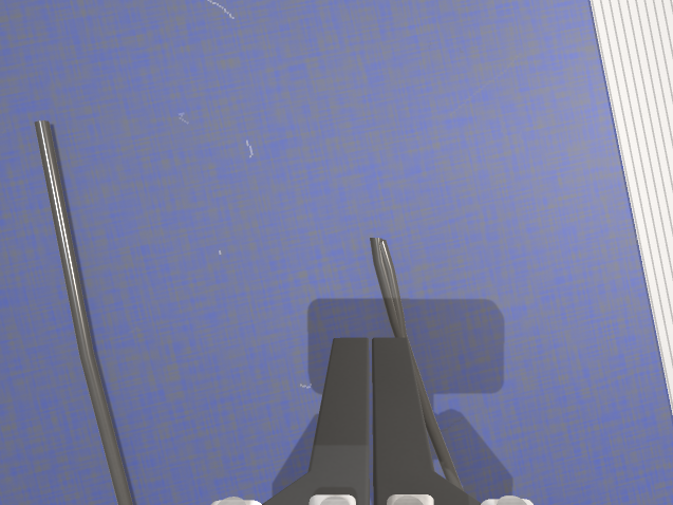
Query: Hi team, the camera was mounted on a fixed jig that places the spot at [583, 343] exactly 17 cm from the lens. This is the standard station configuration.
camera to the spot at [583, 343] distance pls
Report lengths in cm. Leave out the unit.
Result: 17
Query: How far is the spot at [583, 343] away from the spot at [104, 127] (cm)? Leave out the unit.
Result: 14
